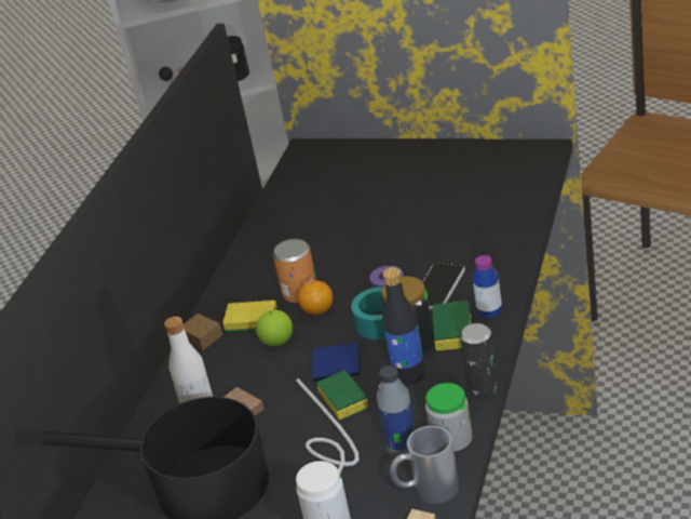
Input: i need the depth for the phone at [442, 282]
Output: 2.67 metres
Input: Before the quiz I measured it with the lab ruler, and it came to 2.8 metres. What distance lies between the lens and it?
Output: 2.8 metres
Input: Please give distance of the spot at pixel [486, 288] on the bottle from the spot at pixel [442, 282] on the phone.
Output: 0.17 metres
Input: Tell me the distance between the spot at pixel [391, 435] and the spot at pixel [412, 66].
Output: 1.12 metres
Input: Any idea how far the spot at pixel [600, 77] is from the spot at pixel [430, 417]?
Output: 3.14 metres
